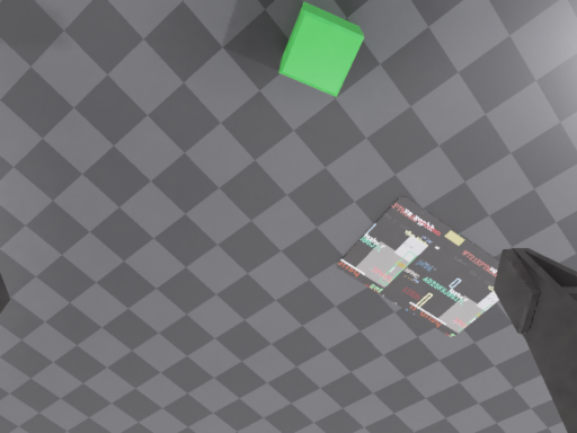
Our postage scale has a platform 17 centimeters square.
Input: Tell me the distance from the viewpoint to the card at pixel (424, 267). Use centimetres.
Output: It's roughly 26.6 cm from the lens.
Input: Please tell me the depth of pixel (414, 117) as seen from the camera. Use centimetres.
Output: 22.5 cm from the camera.
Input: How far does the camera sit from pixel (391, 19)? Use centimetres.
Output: About 20.5 cm.
